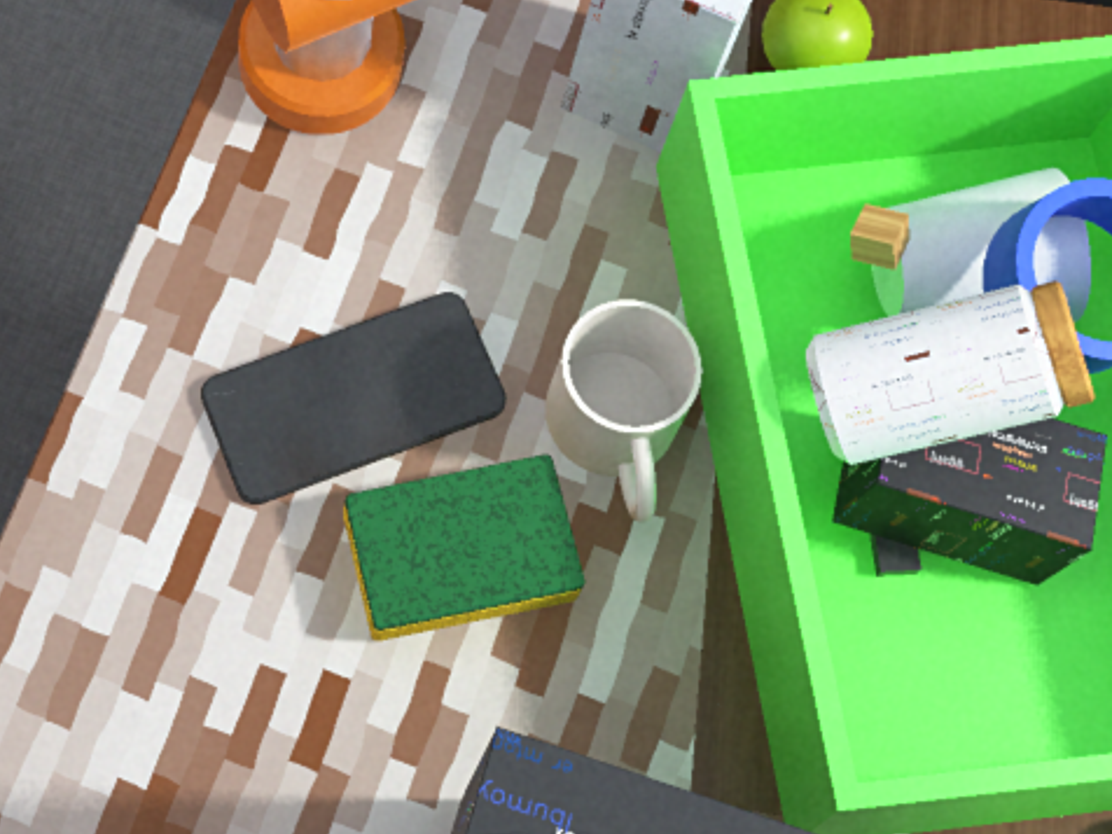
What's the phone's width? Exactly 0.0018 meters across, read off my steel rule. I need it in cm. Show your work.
0.0018 meters can't be right, so I'll go by the picture.
Depth ~ 146.0 cm
Edge pixels: (330, 334), (377, 461)
Size in pixels = sqrt((377 - 330)**2 + (461 - 334)**2) = 135 px
Focal length ~ 2660 px
True size = depth * size in pixels / focal length = 146.0 * 135 / 2660 = 7.4 cm
